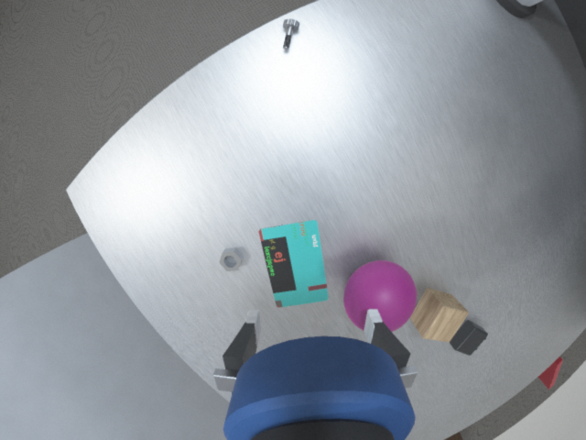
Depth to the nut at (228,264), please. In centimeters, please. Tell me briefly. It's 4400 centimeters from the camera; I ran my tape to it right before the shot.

4400 centimeters can't be right. It looks like about 23.5 centimeters.

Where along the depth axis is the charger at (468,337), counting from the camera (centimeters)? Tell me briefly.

Around 24.4 centimeters.

